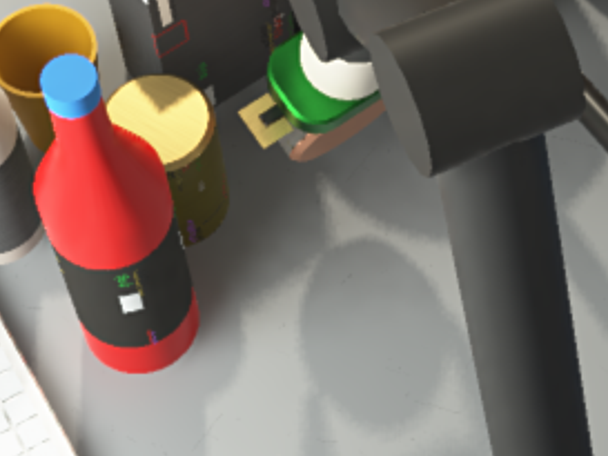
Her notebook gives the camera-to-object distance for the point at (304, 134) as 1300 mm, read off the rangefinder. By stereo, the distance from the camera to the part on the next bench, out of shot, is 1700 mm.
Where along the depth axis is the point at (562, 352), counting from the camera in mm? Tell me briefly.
That's 1045 mm.
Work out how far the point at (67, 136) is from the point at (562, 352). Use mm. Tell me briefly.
I get 296 mm.
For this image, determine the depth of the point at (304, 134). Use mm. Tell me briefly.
1300 mm from the camera.
